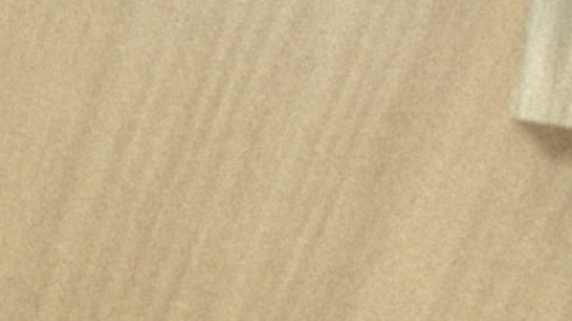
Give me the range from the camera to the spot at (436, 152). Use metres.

0.269 meters

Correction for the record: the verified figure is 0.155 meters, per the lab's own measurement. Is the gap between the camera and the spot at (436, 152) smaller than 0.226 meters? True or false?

True

